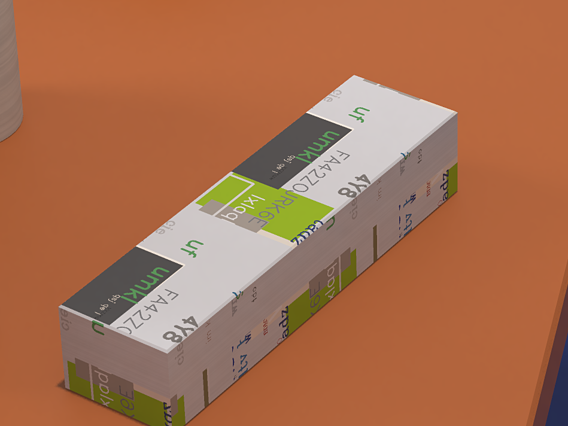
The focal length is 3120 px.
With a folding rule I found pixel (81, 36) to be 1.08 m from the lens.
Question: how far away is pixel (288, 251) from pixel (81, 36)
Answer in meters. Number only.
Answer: 0.19

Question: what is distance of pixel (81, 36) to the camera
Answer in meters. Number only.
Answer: 1.08

